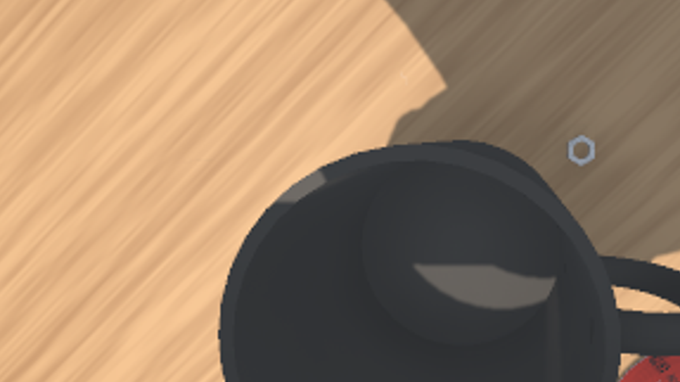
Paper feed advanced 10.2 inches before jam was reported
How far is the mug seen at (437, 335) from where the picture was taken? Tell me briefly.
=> 9 inches from the camera.
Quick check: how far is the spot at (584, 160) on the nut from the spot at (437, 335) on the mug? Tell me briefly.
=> ~3.4 inches
